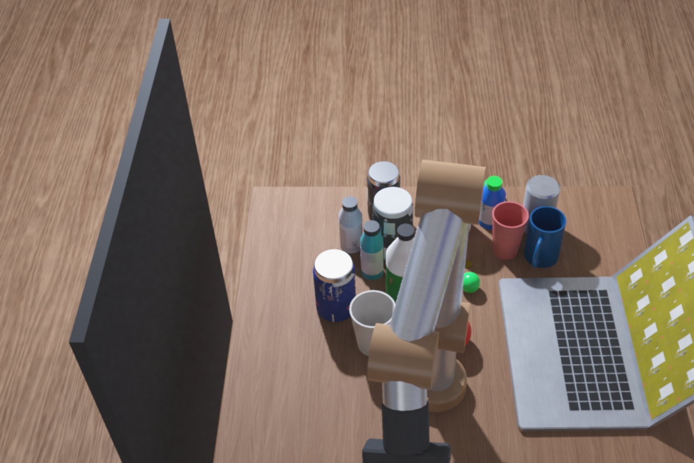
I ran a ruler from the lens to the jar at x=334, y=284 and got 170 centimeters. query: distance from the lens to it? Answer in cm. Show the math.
Distance from the camera ≈ 170.0 cm (as stated)
No estimate is needed, so the answer is 170.0 cm.
